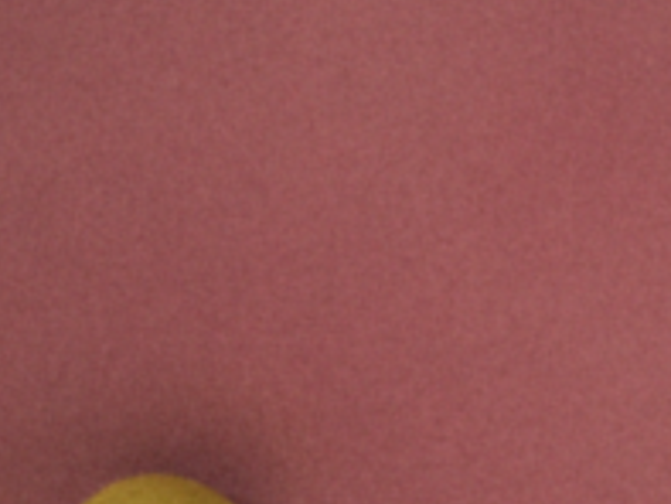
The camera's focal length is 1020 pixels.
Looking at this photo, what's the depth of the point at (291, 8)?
Around 16.4 centimetres.

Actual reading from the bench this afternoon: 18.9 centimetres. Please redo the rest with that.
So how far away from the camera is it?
18.9 centimetres.

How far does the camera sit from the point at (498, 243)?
Around 19.8 centimetres.

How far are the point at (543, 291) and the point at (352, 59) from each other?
Around 5.9 centimetres.

